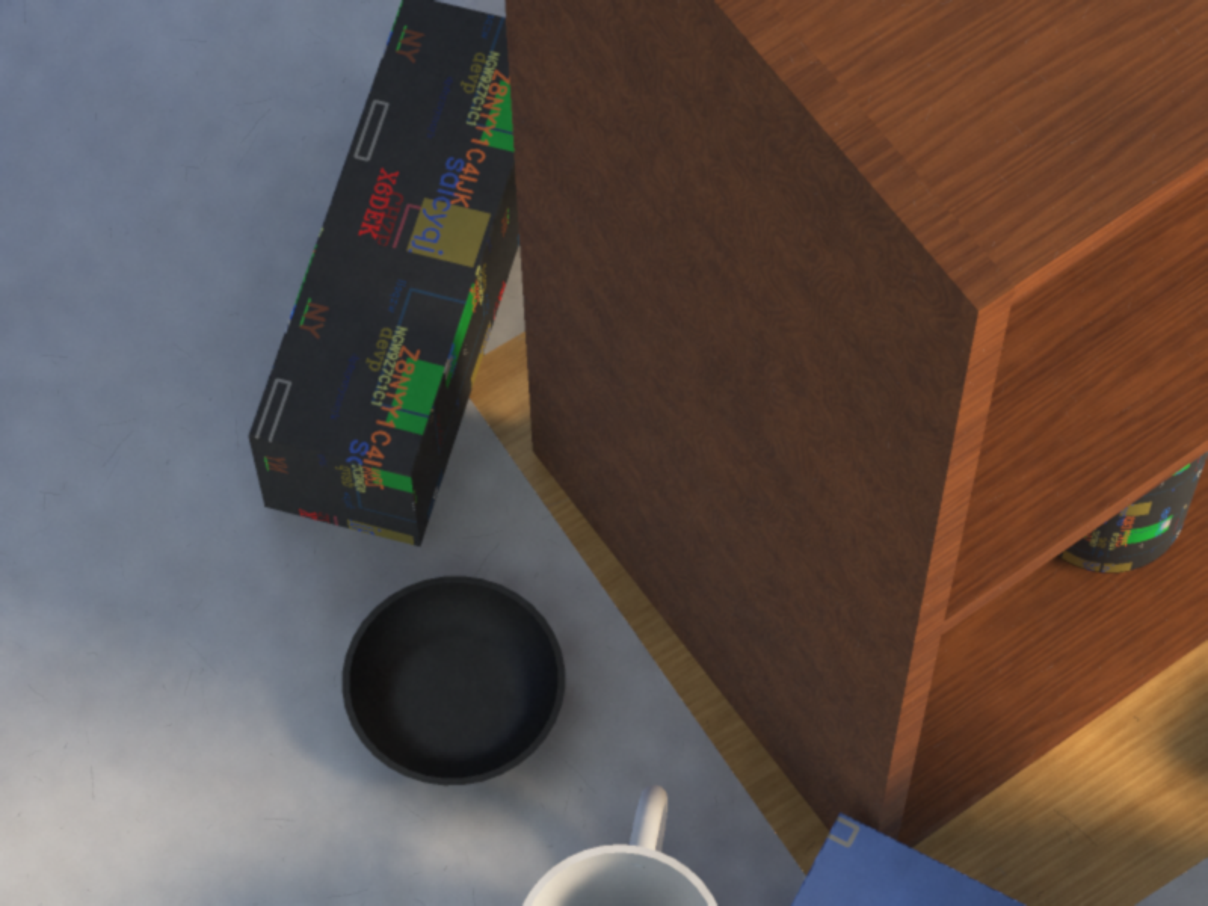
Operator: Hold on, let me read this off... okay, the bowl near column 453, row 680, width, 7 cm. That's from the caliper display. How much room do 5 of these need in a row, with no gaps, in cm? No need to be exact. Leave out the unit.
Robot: 35
